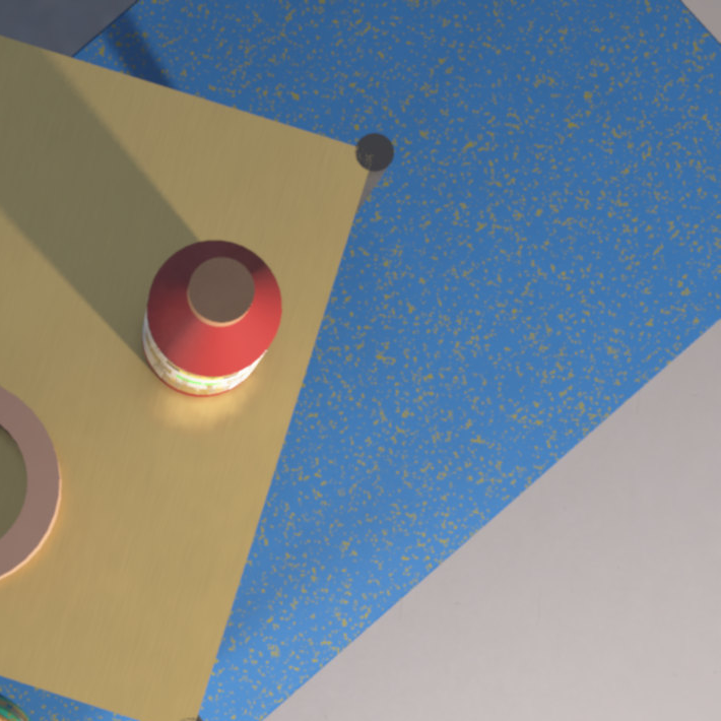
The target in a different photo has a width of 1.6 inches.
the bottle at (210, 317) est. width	2.5 inches
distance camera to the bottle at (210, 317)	35.5 inches
